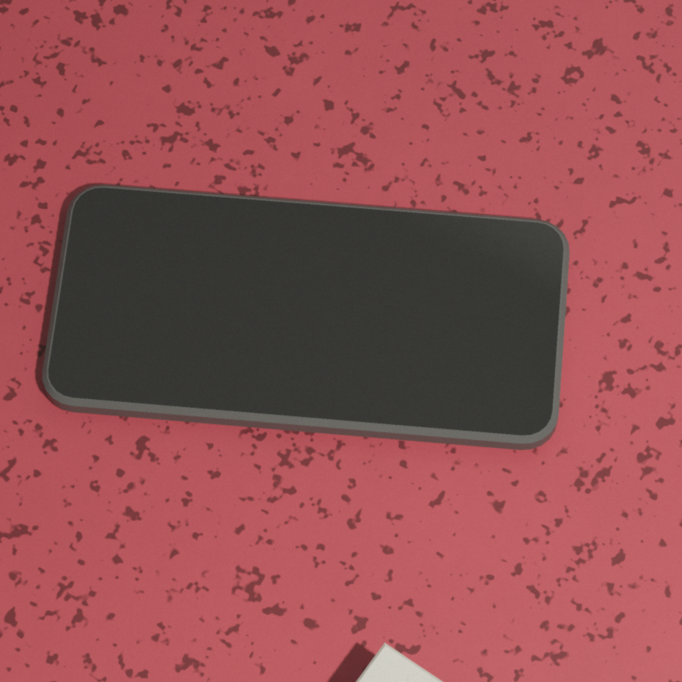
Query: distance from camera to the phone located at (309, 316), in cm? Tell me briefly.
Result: 80.7 centimetres or so.
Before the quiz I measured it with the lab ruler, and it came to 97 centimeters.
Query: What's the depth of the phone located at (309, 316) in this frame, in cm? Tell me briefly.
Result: You said it's 97 centimetres.
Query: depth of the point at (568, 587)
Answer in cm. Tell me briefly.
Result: 93.7 centimetres.
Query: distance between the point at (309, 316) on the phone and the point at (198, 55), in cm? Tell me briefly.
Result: Straight line: 12.3 centimetres.
